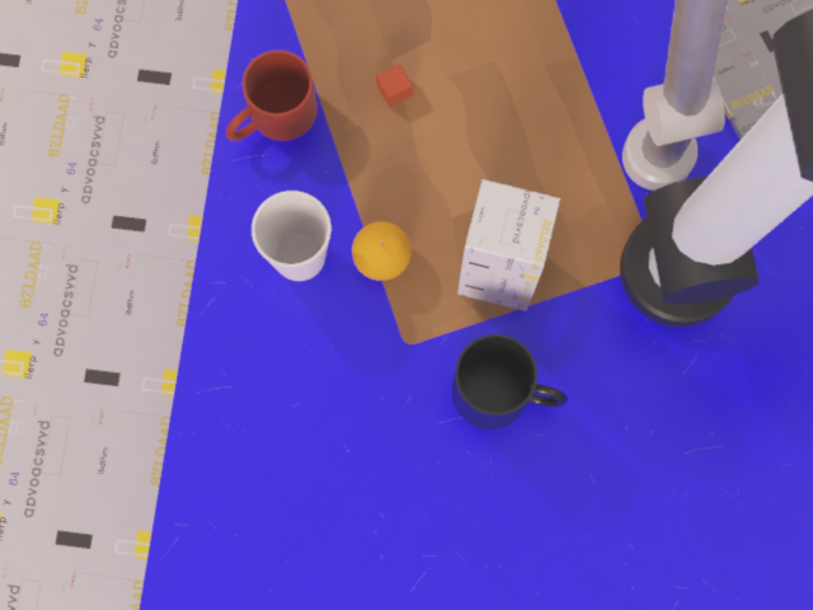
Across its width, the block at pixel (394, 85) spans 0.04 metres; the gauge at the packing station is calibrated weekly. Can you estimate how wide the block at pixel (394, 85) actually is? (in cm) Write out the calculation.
Physical size = 4.0 cm (from the question)
So the width is 4.0 cm.
